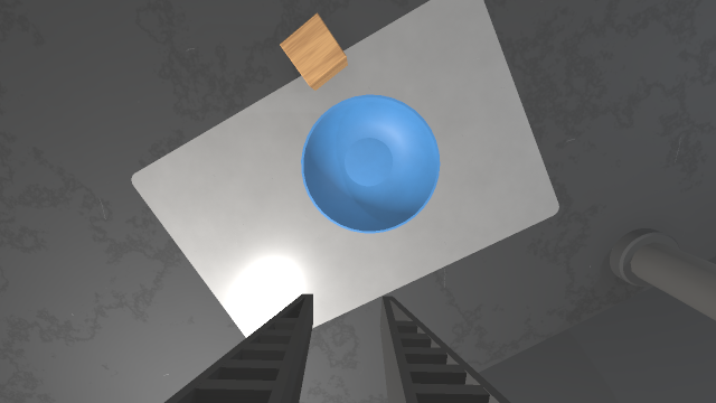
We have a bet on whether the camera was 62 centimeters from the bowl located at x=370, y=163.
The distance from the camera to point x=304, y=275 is 46.9 centimeters.
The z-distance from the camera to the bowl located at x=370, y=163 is 41.9 centimeters.
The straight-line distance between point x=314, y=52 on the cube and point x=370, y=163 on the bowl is 16 centimeters.
